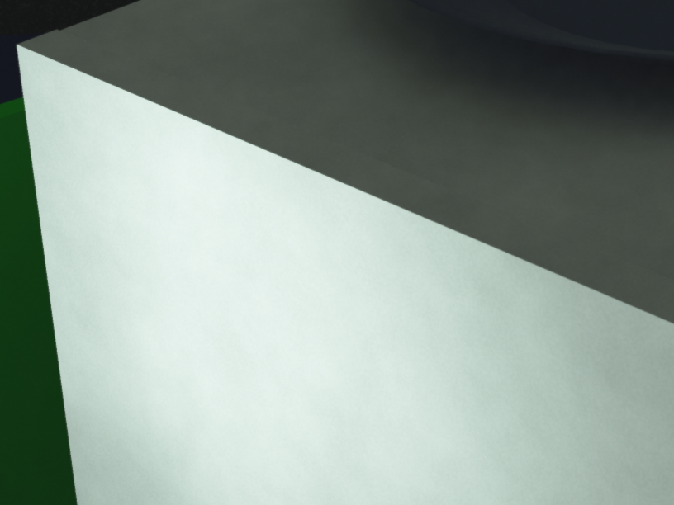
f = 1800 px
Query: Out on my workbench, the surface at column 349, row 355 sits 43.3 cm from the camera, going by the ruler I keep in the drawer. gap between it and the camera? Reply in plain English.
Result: It's 43.3 cm.
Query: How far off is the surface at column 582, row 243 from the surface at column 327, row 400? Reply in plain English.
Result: Straight line: 9.2 cm.
